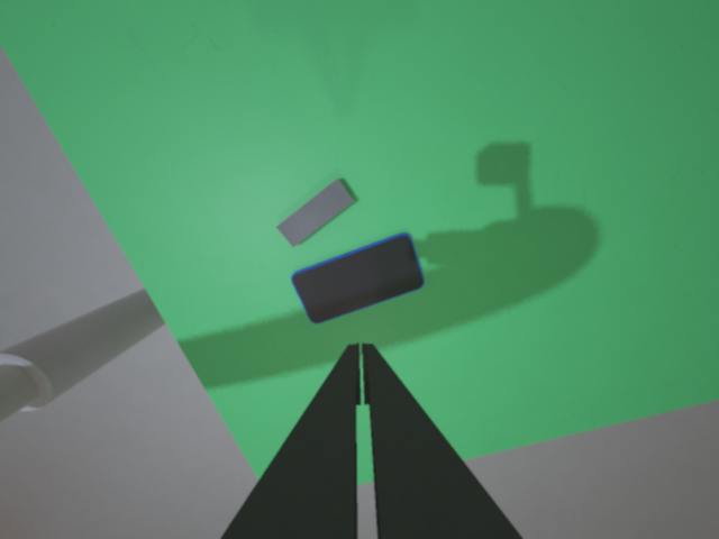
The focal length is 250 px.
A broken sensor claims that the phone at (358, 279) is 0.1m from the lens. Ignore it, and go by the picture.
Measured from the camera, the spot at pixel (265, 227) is 0.29m away.
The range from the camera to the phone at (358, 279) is 0.3m.
